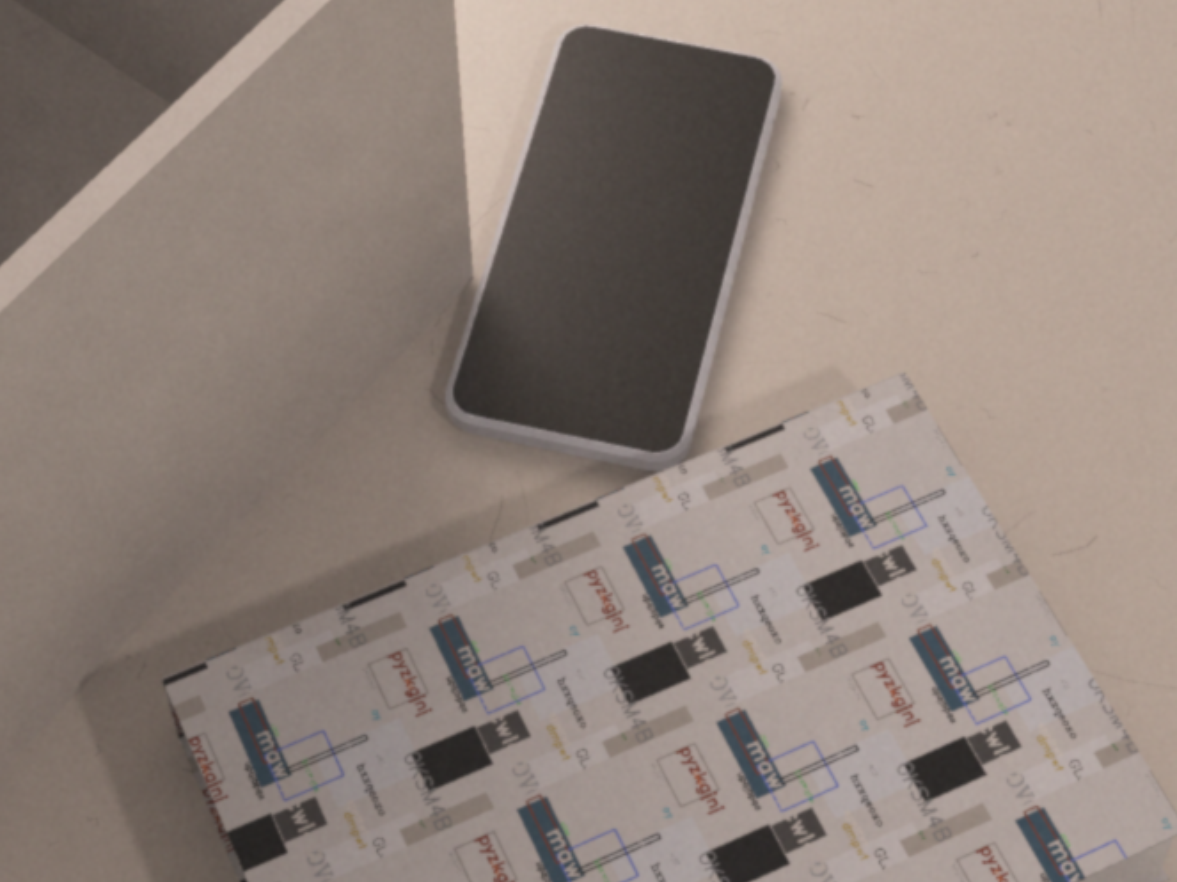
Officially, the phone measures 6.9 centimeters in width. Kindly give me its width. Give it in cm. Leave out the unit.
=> 6.9
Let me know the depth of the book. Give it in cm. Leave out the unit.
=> 75.5
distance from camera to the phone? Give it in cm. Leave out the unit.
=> 87.2
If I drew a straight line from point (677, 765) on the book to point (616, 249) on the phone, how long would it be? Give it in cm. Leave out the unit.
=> 17.1
